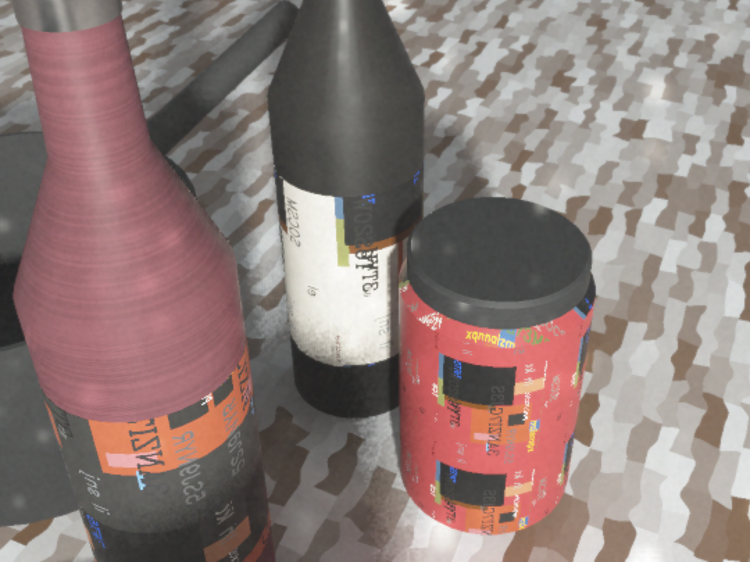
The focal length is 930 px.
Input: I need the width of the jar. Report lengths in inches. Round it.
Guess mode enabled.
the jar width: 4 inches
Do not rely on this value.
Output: 3
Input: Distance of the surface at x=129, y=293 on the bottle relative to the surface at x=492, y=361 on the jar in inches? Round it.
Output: 6
